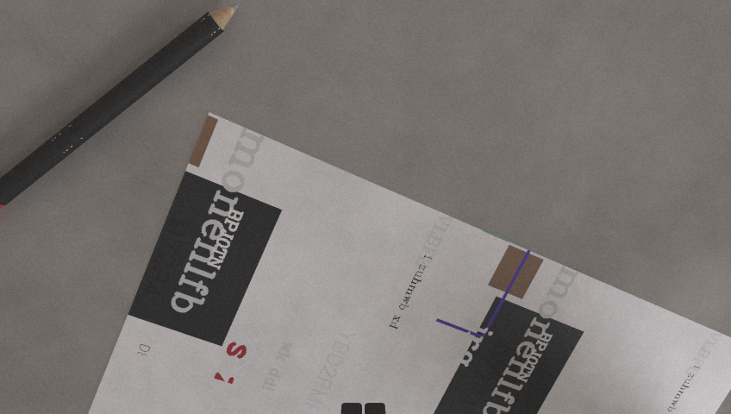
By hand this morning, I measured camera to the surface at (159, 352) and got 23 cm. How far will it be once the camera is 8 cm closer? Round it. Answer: 15 cm
